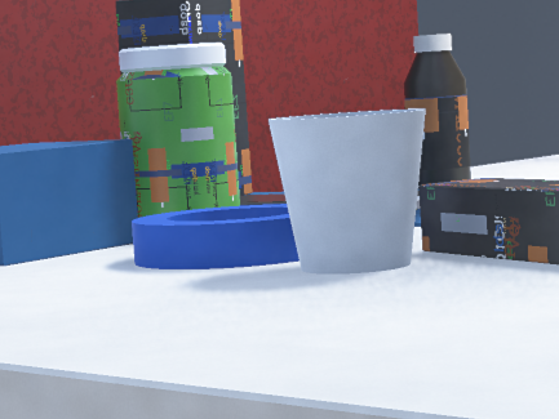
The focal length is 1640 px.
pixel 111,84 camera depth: 1.619 m
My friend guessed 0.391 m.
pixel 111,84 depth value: 1.619 m
